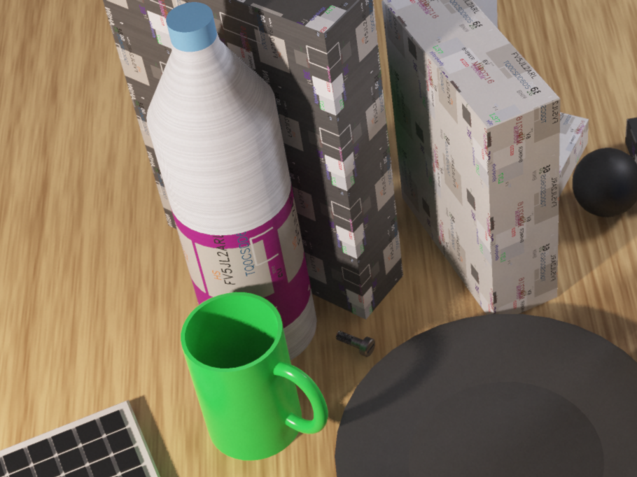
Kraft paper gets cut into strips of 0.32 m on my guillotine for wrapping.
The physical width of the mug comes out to 0.073 m.
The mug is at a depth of 0.996 m.
